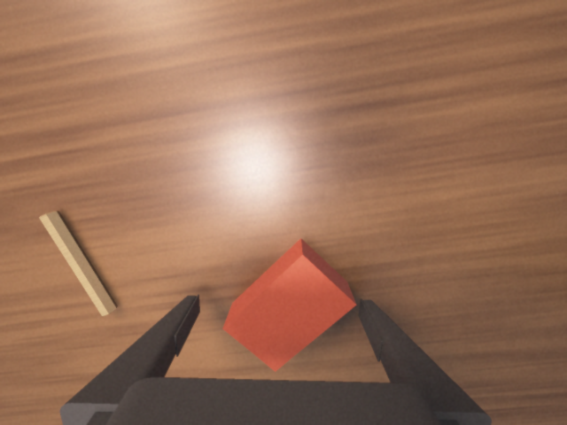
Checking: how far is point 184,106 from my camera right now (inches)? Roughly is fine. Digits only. 5
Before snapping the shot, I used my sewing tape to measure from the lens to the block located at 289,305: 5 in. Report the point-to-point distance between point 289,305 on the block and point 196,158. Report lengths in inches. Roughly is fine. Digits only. 3
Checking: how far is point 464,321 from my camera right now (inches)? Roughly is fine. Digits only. 6
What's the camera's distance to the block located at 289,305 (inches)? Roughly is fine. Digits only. 5
